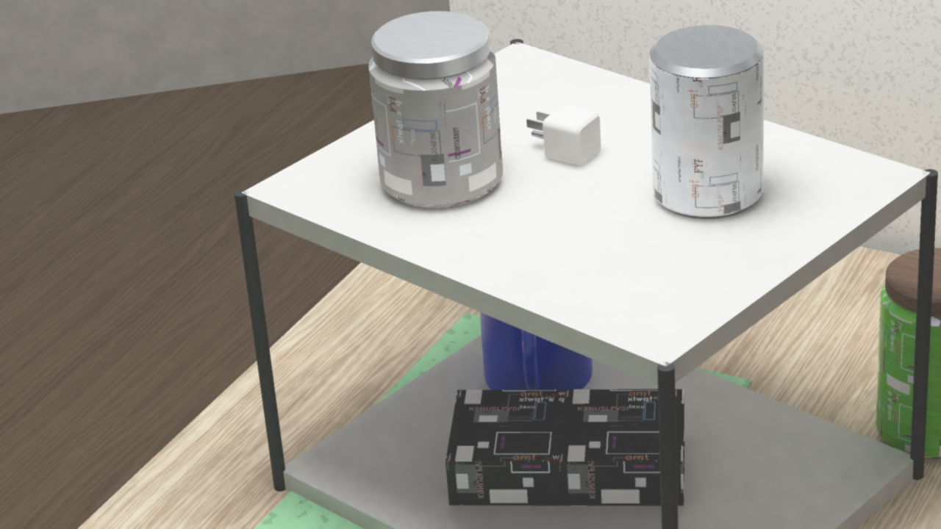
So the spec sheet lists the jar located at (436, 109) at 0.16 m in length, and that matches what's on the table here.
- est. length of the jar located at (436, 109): 0.16 m
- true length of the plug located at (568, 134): 0.06 m
